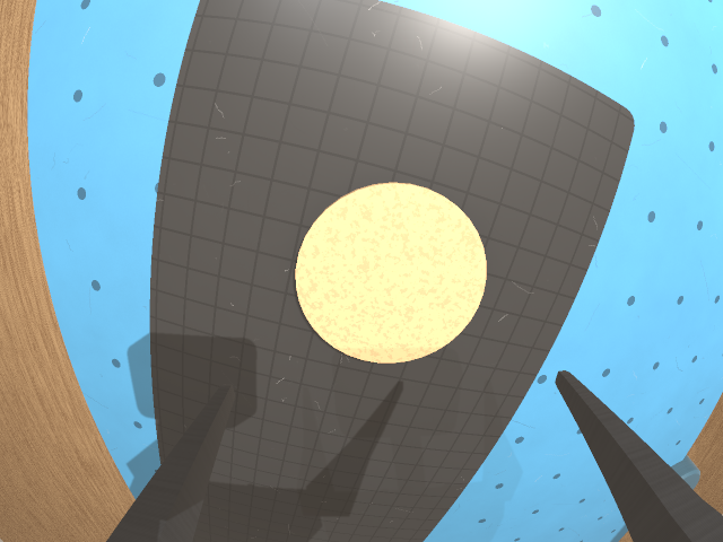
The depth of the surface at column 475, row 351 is 7.1 inches.
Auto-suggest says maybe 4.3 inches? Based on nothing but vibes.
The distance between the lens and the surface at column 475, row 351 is 7.1 inches.
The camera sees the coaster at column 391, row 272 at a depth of 6.3 inches.
